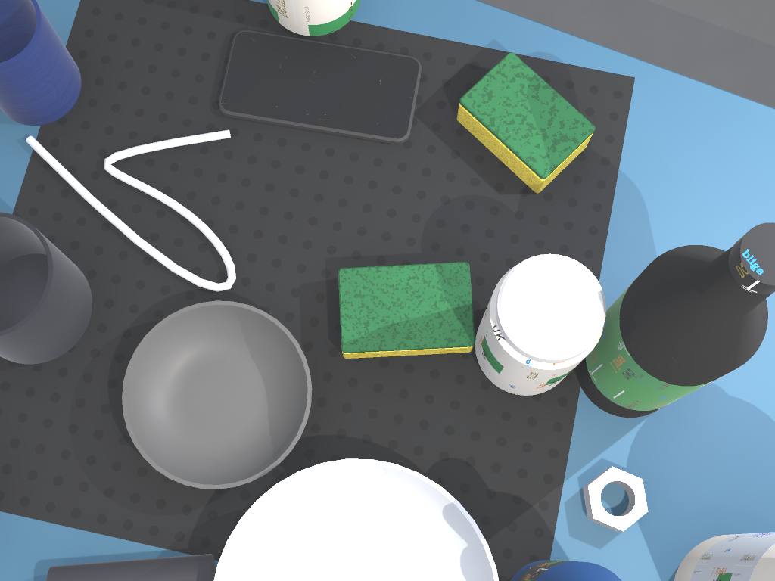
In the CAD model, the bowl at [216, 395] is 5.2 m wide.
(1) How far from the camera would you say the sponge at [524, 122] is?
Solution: It's roughly 30.9 inches from the lens.
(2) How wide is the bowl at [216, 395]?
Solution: I think there's been a mix-up: it looks like 5.2 inches, not 5.2 m.
